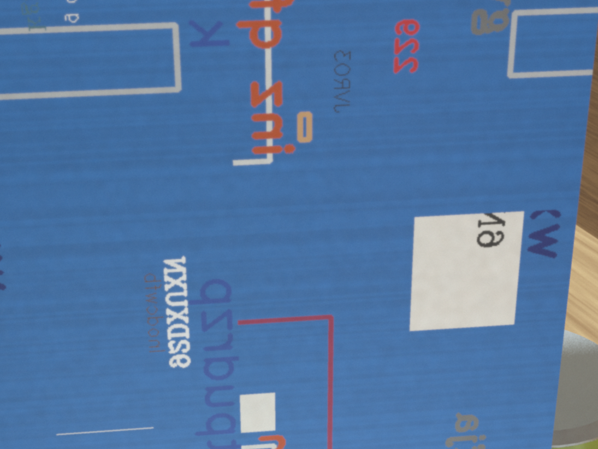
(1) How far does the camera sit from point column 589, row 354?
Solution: approx. 53 centimeters
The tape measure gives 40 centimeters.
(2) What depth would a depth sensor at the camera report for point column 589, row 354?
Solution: 40 centimeters
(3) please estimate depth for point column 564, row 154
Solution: approx. 27 centimeters
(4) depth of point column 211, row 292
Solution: approx. 28 centimeters
